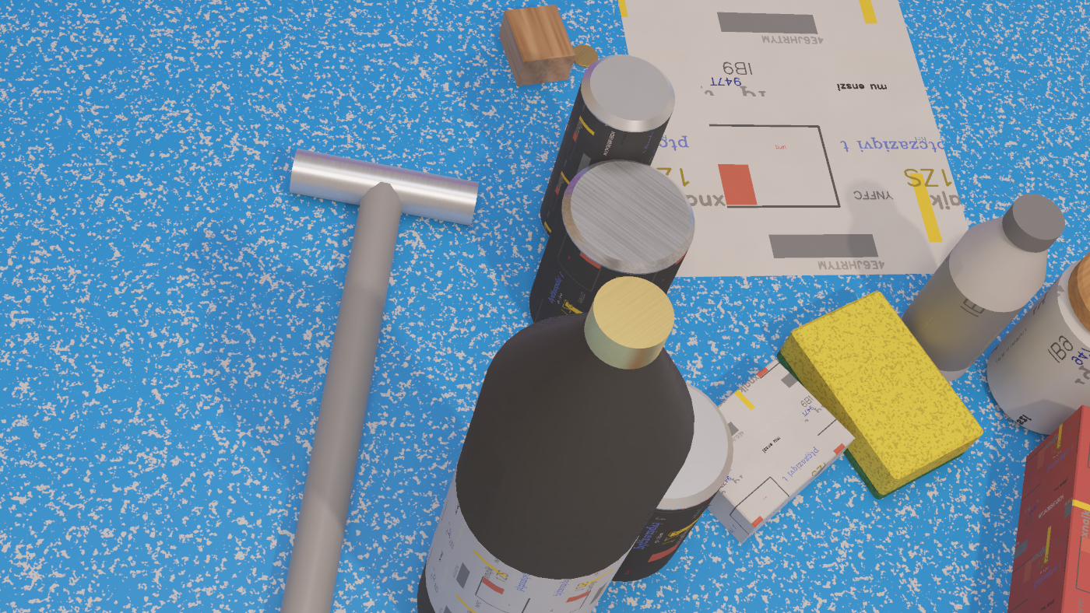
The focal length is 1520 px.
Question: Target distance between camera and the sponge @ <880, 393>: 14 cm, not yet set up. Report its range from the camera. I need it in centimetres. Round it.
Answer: about 88 cm

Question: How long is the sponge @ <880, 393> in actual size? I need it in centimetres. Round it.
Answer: about 11 cm

